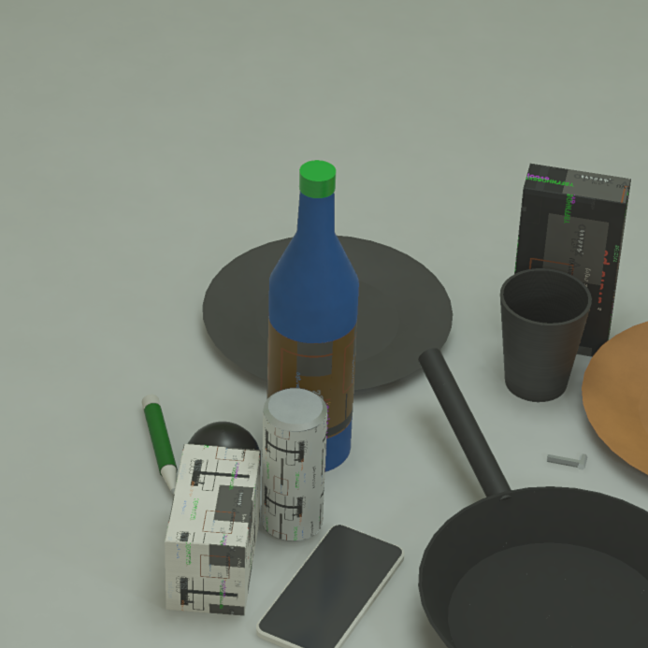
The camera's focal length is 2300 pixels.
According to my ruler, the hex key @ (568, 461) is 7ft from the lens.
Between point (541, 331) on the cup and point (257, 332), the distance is 1ft.
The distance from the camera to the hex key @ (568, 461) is 7ft.
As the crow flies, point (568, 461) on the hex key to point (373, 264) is 1ft.
